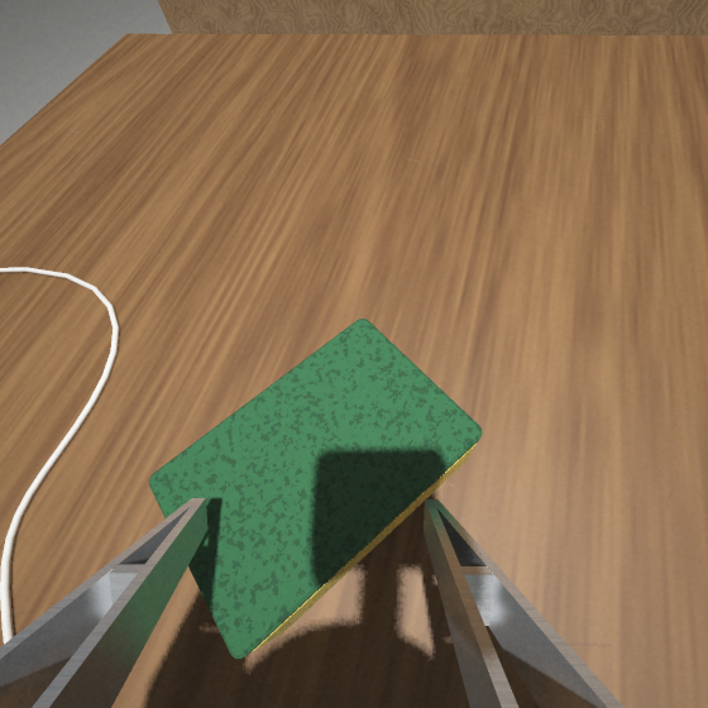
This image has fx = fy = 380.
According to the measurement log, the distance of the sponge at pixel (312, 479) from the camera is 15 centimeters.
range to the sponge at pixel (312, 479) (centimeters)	15
